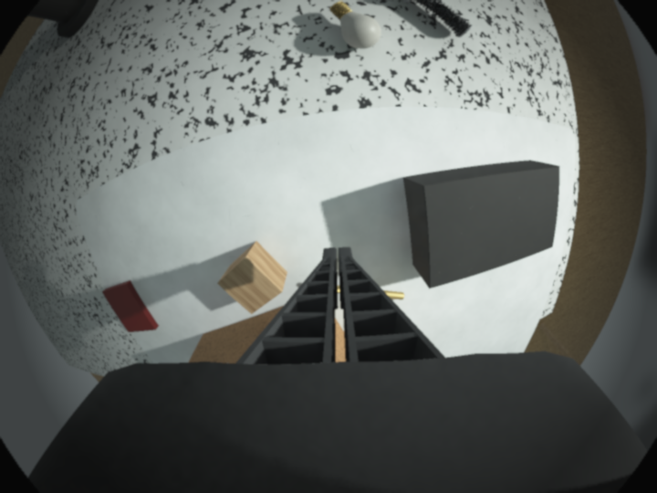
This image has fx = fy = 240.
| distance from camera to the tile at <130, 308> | 23 cm |
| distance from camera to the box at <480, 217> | 16 cm |
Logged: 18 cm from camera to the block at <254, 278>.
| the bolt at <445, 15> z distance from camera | 11 cm |
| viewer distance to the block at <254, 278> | 18 cm |
